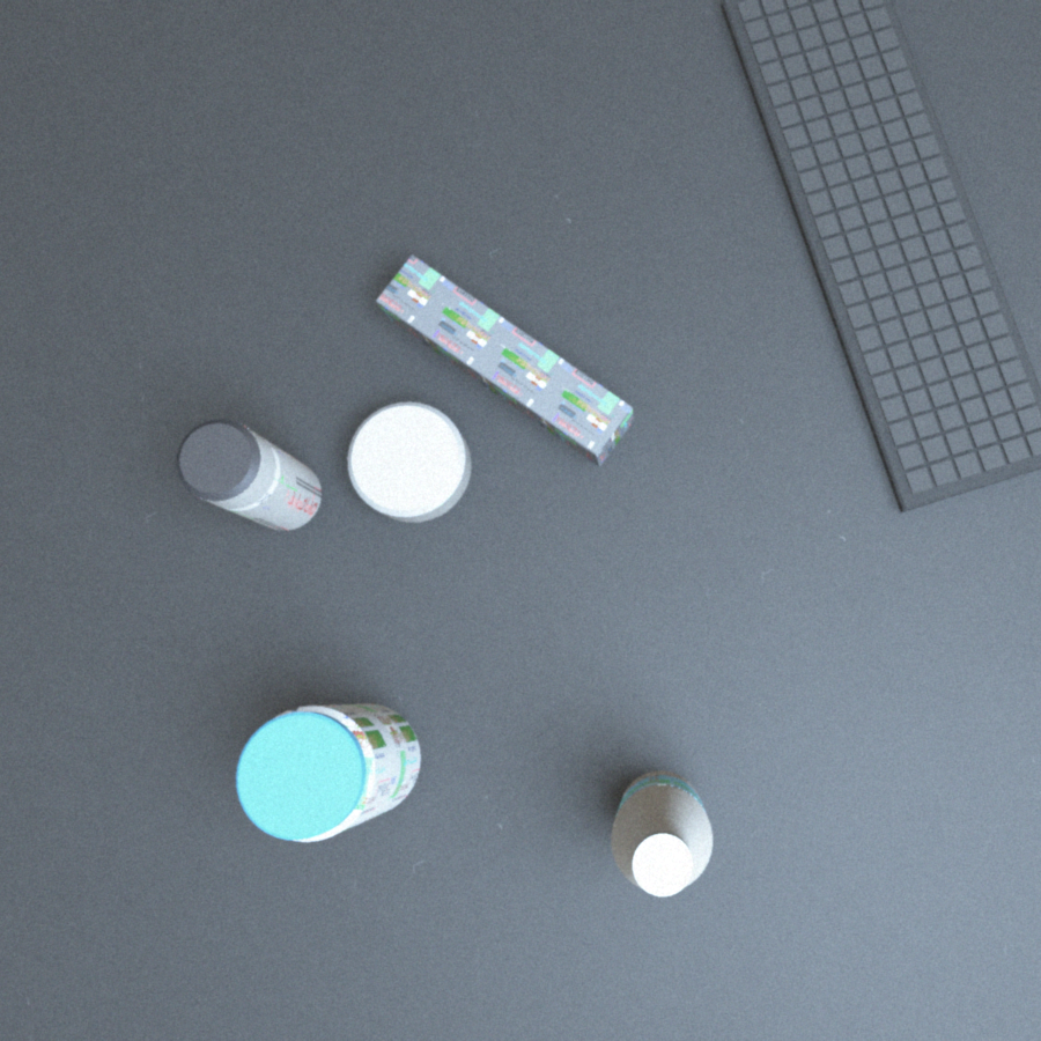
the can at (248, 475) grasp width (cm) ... 5
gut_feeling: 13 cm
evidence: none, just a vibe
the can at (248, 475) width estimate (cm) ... 5
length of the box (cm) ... 20
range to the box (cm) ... 78
